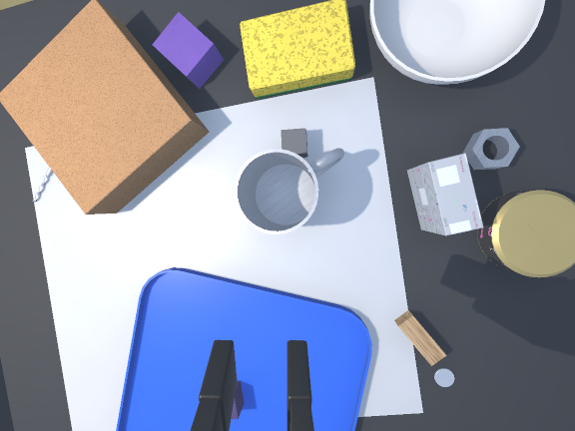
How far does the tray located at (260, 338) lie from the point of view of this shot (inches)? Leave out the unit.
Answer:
14
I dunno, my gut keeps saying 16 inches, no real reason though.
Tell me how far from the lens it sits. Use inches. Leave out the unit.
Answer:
14
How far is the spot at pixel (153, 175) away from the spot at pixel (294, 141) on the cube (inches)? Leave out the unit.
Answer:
7
